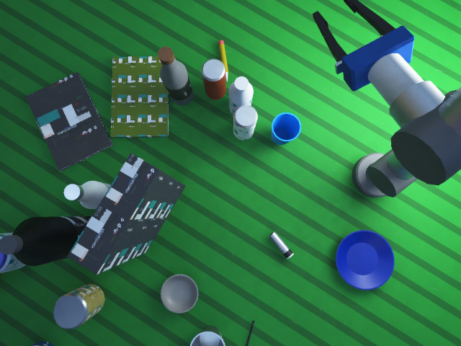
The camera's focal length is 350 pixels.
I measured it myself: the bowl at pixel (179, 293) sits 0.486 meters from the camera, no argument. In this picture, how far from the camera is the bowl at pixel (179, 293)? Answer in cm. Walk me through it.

Distance from the camera = 48.6 cm, as given
No estimate is needed, so the answer is 48.6 cm.
